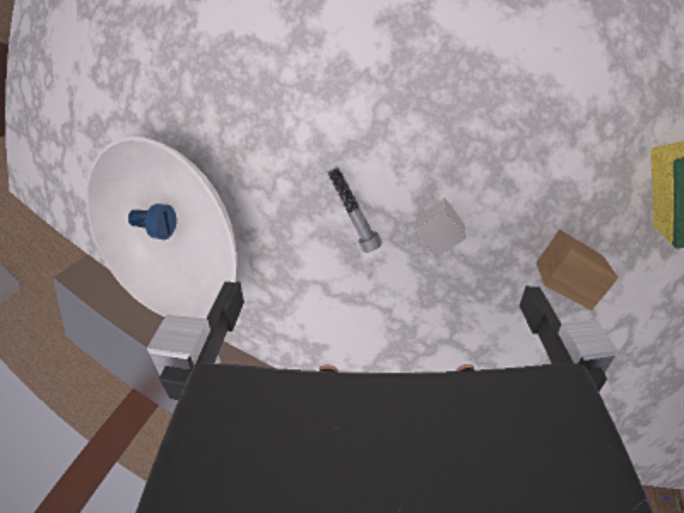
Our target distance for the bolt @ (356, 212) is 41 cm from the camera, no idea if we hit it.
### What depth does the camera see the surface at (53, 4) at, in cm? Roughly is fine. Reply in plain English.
The depth is 23 cm.

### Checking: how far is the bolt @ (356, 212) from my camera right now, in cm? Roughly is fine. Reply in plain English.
Its depth is about 25 cm.

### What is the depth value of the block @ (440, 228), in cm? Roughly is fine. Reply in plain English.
It's roughly 23 cm from the lens.

